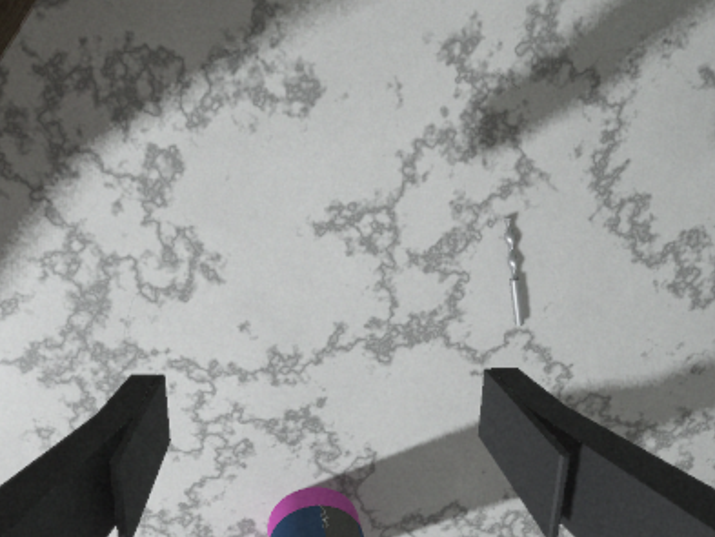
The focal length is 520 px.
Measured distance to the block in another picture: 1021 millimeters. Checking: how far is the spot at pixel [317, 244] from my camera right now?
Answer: About 250 millimeters
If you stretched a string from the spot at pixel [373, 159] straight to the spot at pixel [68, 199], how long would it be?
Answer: About 142 millimeters
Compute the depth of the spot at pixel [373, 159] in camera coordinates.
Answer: About 245 millimeters
